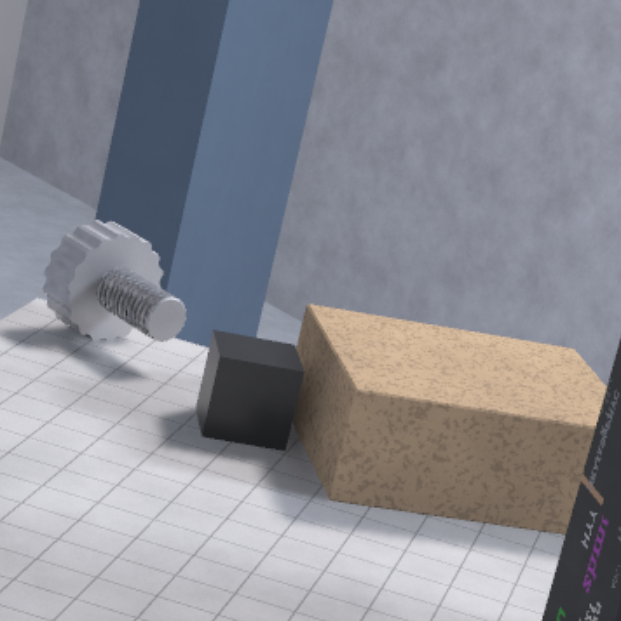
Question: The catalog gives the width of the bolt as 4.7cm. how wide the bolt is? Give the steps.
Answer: True size = 4.7 cm (your figure)
Answer: 4.7 cm
